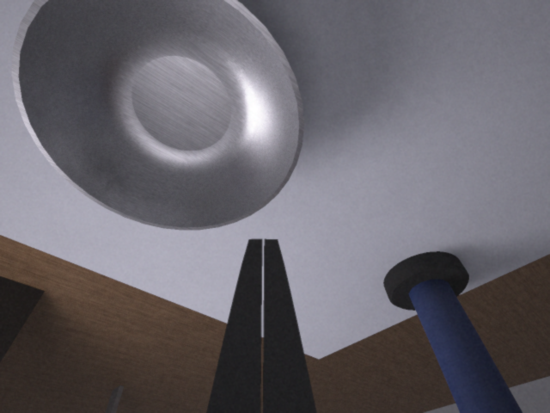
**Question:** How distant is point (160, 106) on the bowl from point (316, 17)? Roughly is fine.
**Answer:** Approximately 12 centimetres

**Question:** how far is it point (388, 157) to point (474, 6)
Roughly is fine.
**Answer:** Approximately 11 centimetres

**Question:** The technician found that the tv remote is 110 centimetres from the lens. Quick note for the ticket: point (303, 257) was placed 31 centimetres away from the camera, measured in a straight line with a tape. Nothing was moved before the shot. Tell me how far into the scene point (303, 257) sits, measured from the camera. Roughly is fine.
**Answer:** 31 centimetres

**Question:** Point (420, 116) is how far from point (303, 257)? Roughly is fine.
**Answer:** Approximately 17 centimetres

